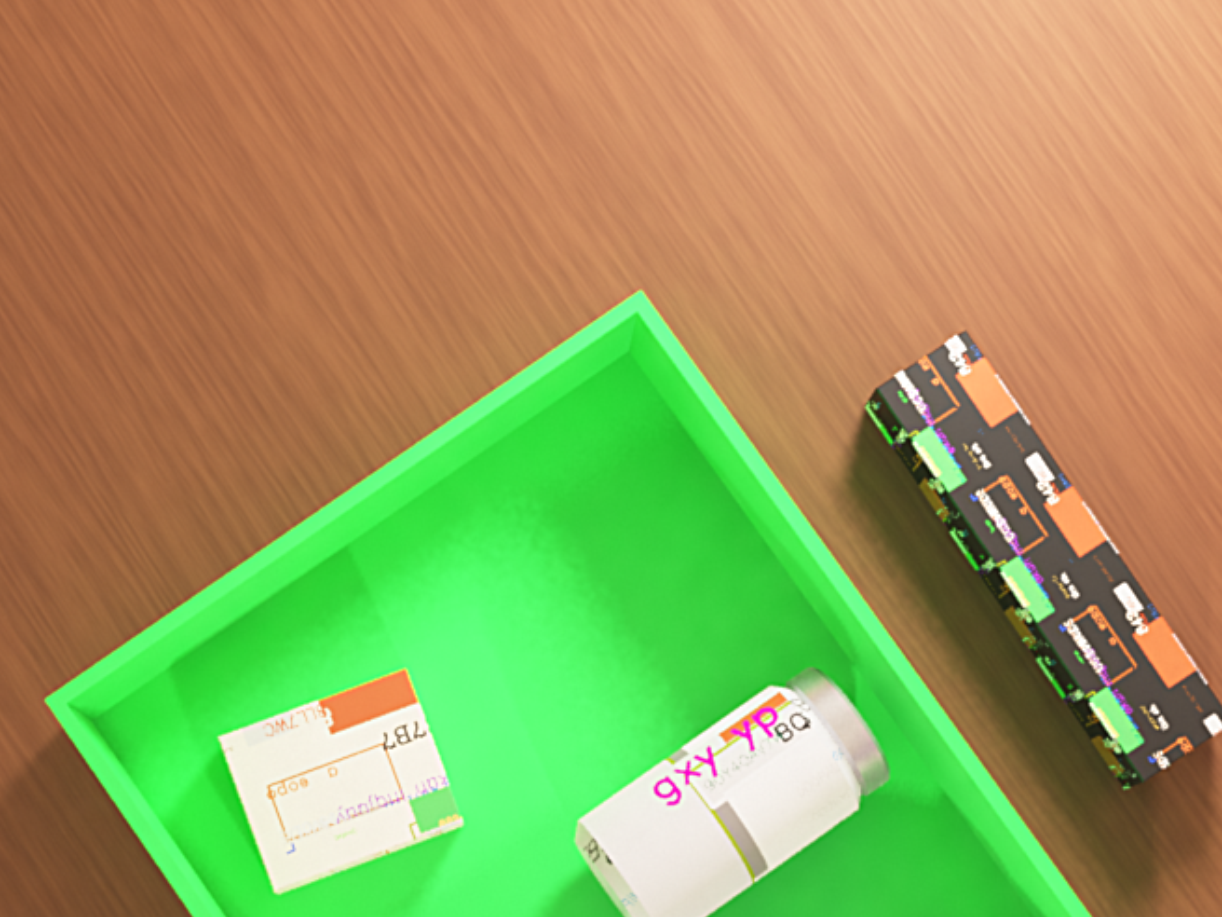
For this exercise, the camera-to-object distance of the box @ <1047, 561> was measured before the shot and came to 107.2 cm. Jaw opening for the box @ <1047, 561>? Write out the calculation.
Distance = 107.2 cm, as given
Edges: (995, 595), (1098, 525)
Span in pixels = sqrt((1098 - 995)^2 + (595 - 525)^2) = 125 px
Focal length: about 2840 px
Physical span = distance * span in pixels / focal length = 107.2 * 125 / 2840 = 4.7 cm
